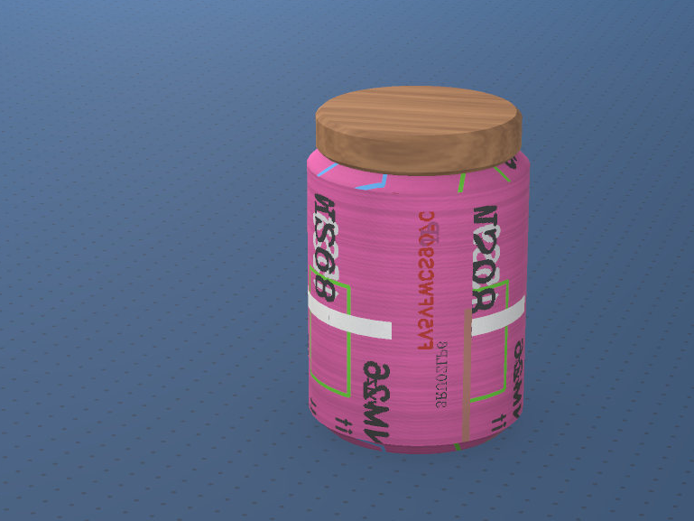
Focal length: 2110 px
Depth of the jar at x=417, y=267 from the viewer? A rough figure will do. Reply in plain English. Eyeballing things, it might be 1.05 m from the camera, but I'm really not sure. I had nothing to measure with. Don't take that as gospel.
Approximately 0.75 m.
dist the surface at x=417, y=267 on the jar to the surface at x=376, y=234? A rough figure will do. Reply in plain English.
~0.02 m
